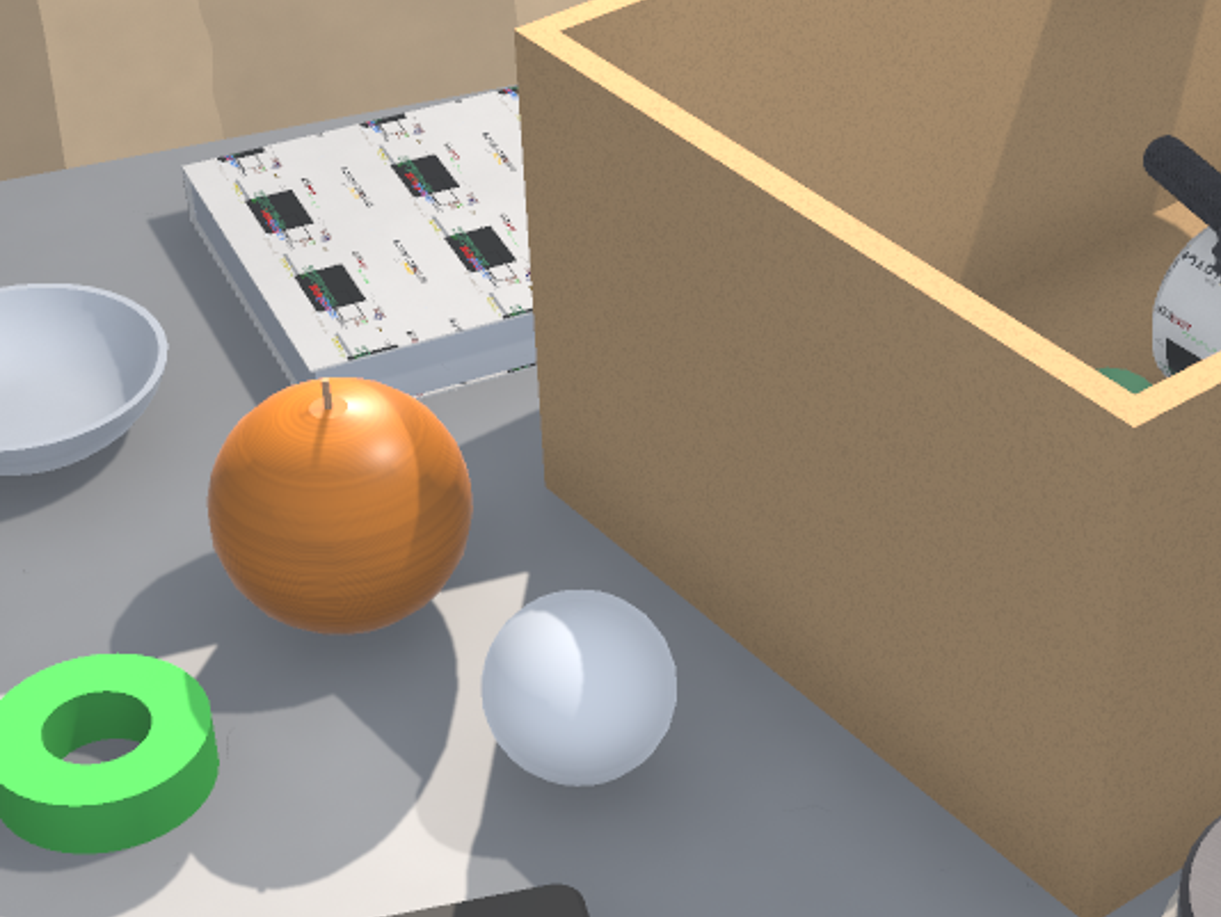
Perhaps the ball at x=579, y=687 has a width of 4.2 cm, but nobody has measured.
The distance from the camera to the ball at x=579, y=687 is 80 cm.
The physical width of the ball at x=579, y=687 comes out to 5.5 cm.
